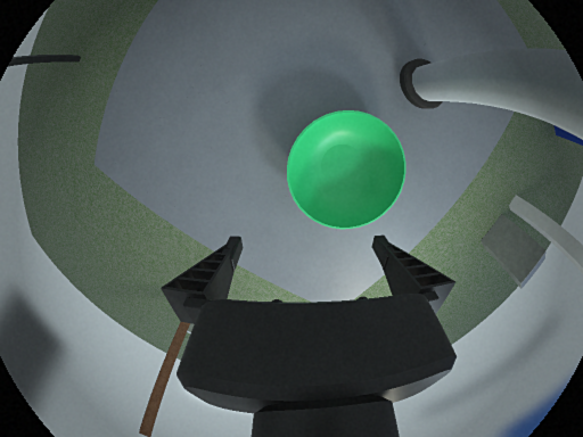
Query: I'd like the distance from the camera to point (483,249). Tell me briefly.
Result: 140.5 cm, roughly.
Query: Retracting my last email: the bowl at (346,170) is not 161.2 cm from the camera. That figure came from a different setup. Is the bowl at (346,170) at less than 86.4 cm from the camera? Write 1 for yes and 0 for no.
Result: 1
